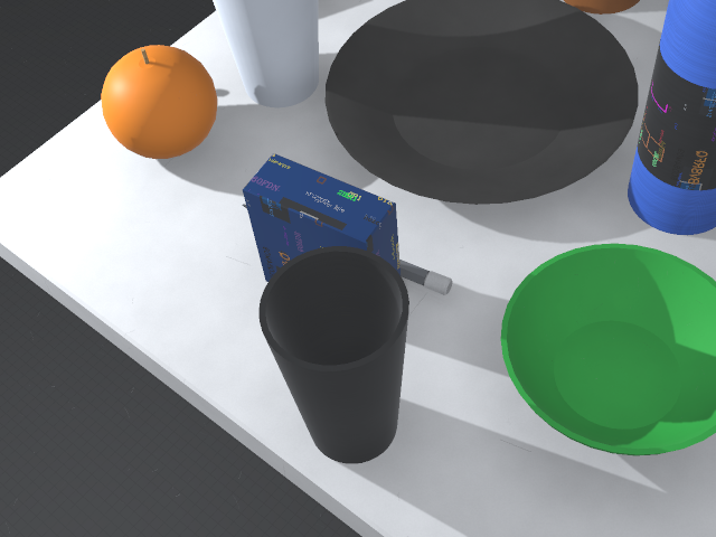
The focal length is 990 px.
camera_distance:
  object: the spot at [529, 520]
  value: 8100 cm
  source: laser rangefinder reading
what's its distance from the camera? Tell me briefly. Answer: Roughly 48.2 cm. The 8100 cm figure must have the wrong number or unit.
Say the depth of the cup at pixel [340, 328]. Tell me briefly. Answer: It's about 49.2 cm away.
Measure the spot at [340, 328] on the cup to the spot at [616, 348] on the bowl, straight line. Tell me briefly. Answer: Somewhere around 15.3 cm.
